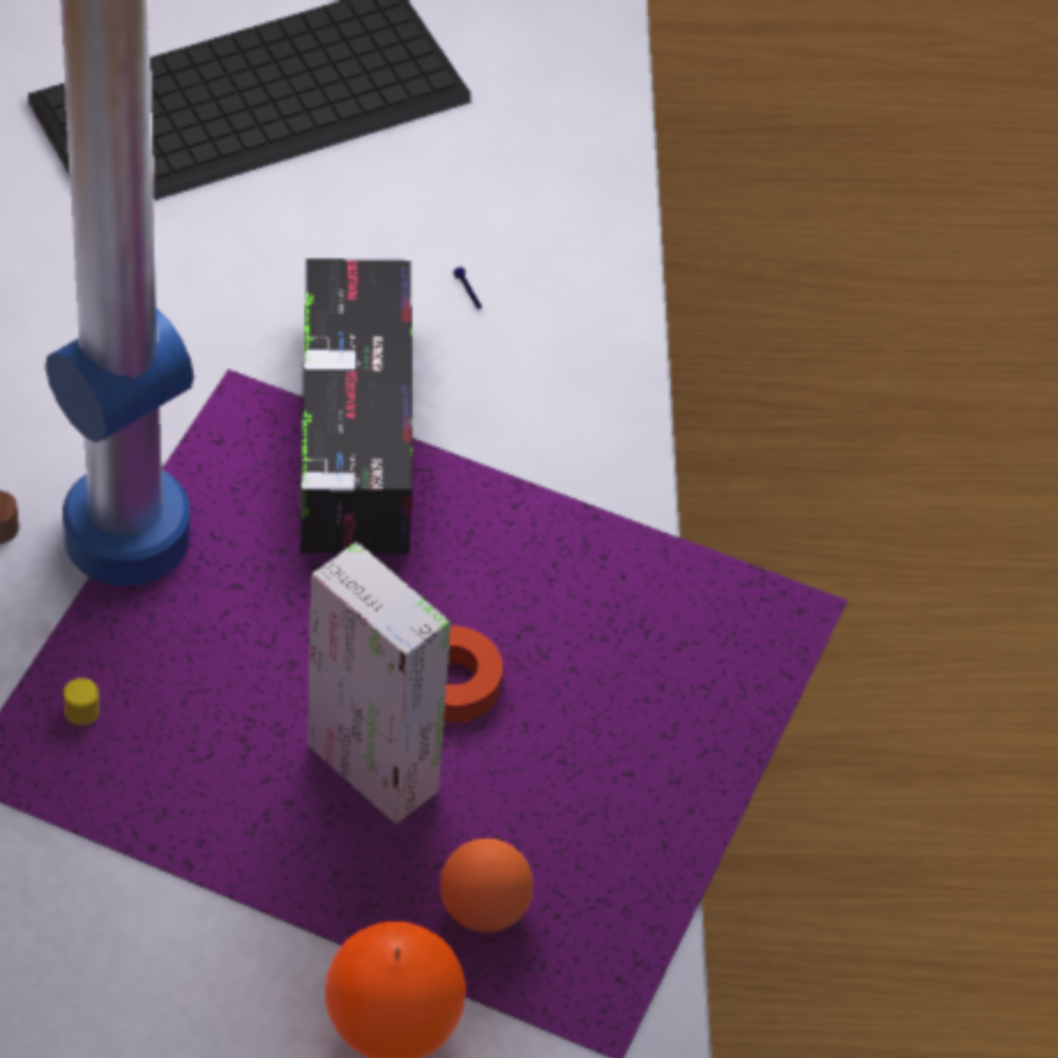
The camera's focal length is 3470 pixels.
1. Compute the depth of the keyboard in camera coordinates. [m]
2.55 metres.
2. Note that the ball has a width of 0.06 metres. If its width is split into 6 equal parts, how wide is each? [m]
0.01 metres.
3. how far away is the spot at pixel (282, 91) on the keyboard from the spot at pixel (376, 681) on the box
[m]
0.67 metres.
